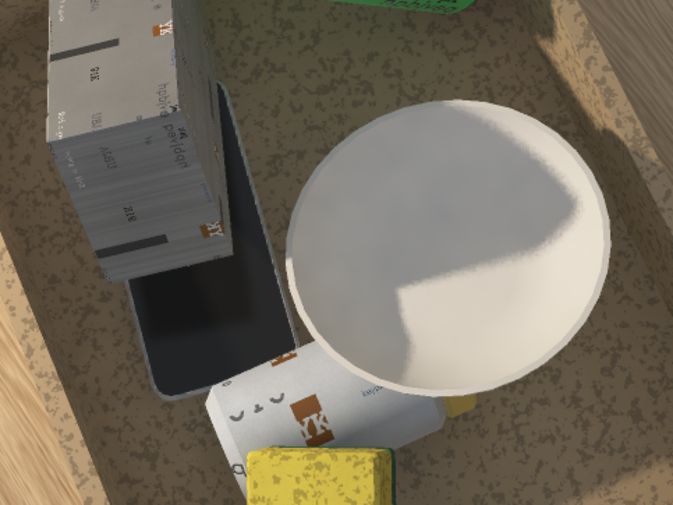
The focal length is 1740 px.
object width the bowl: 0.144 m
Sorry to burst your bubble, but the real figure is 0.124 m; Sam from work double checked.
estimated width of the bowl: 0.124 m
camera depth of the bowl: 0.698 m
